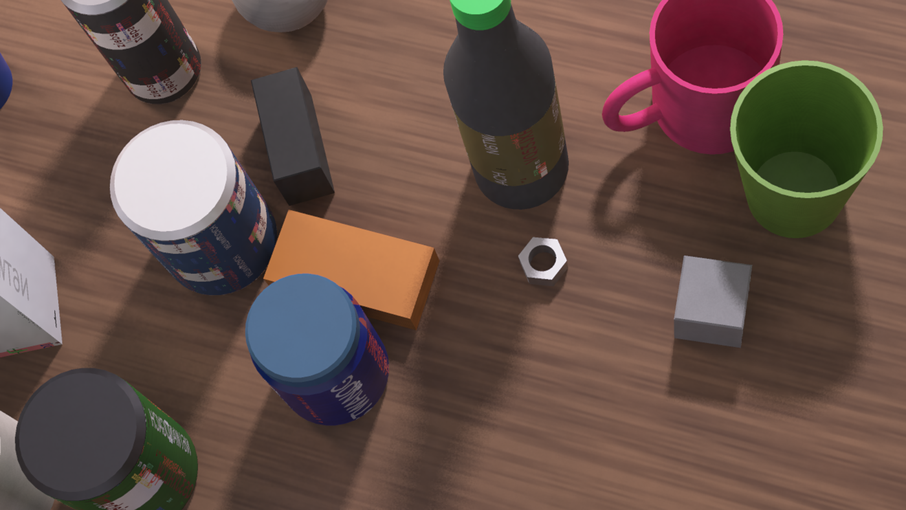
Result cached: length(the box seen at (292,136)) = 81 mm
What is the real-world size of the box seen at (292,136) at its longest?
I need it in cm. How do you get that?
Actual size ~ 8.1 cm (as stated)
No estimate is needed, so the answer is 8.1 cm.
